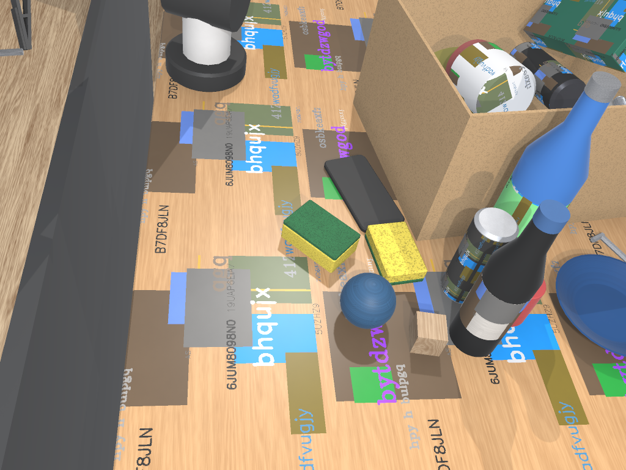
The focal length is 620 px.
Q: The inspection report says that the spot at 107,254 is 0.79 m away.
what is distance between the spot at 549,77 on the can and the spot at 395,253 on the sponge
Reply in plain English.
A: A straight line from the spot at 549,77 on the can to the spot at 395,253 on the sponge would be 0.257 m long.
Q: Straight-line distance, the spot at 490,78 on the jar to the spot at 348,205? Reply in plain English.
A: In the real scene, the spot at 490,78 on the jar and the spot at 348,205 are separated by 0.206 m, point to point.
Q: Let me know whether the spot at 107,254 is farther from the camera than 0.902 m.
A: no
